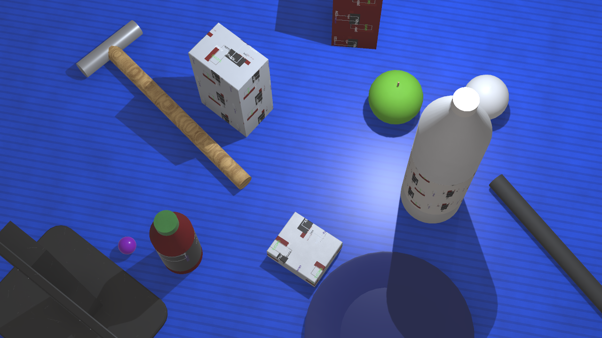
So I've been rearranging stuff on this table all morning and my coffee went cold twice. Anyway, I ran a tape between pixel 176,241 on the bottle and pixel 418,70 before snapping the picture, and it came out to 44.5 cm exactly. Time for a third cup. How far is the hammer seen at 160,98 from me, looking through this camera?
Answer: The depth is 120.1 cm.
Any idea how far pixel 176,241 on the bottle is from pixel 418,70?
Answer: 44.5 cm
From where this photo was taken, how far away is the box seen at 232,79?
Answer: Depth: 107.5 cm.
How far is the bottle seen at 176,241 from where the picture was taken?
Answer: The depth is 103 cm.
